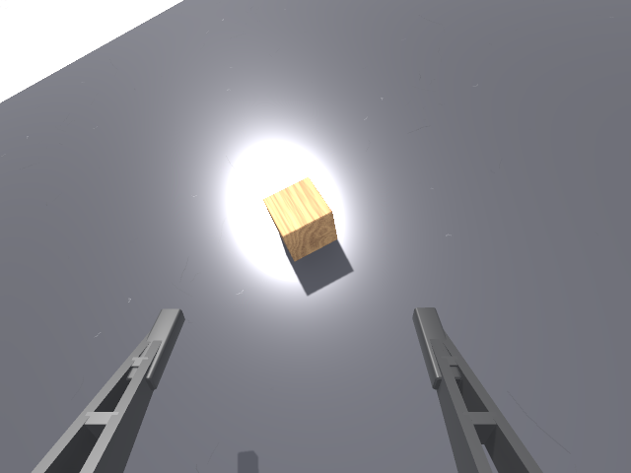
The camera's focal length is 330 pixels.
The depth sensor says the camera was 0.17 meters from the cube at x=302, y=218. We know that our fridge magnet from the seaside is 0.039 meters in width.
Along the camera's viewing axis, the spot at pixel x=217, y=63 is 0.309 meters out.
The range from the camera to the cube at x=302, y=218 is 0.17 meters.
